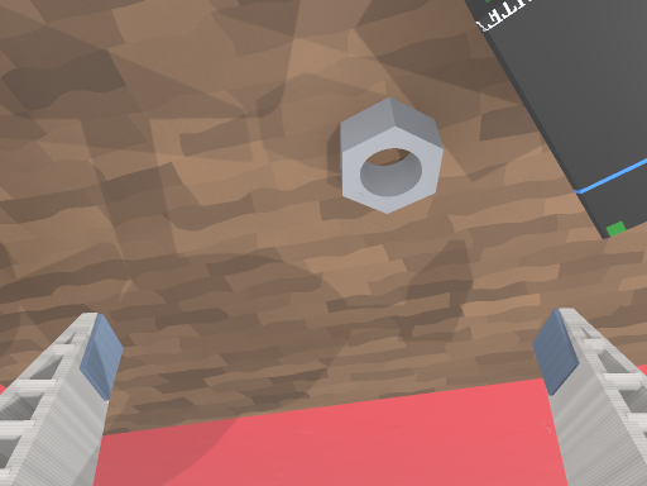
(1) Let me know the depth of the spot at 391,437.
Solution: 0.301 metres
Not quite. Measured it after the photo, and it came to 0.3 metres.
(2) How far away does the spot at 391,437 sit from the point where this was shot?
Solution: 0.3 metres
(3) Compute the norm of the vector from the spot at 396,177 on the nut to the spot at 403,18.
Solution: 0.043 metres
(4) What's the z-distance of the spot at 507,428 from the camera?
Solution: 0.293 metres
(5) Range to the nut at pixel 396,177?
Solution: 0.141 metres
